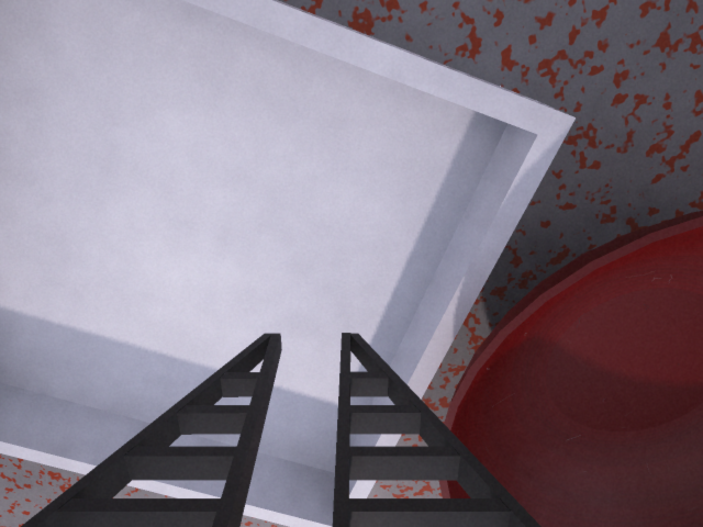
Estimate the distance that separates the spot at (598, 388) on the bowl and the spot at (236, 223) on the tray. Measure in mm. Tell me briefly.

Roughly 177 mm in a straight line.

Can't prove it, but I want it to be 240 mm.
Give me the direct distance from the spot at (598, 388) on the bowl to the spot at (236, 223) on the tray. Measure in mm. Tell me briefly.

Somewhere around 177 mm.

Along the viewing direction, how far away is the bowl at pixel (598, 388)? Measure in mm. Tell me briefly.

Roughly 215 mm from the viewpoint.

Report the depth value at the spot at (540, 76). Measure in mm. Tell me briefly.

Depth: 161 mm.

